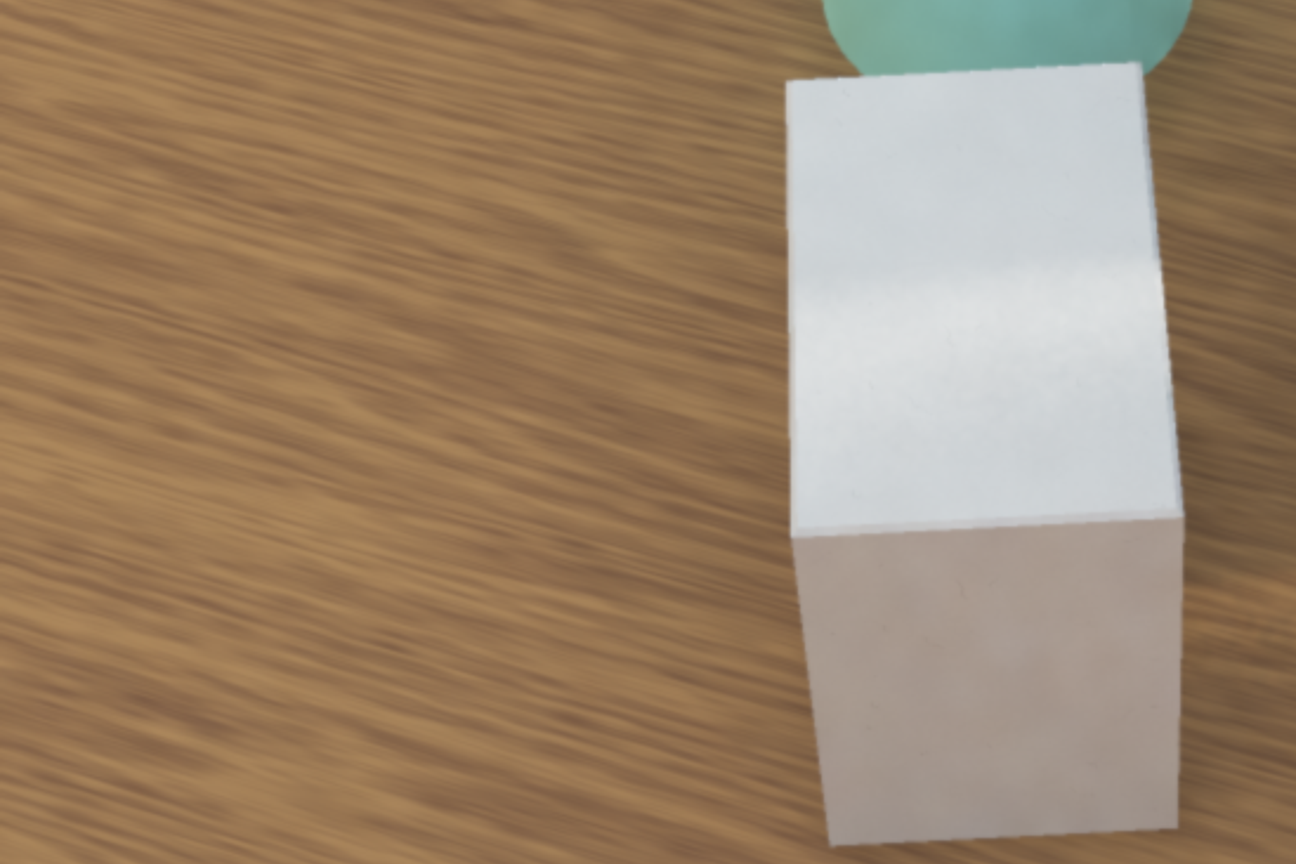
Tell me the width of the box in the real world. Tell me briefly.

Something like 0.046 m.

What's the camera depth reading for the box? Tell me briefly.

Approximately 0.437 m.

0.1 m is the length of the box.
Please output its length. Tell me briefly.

0.1 m.

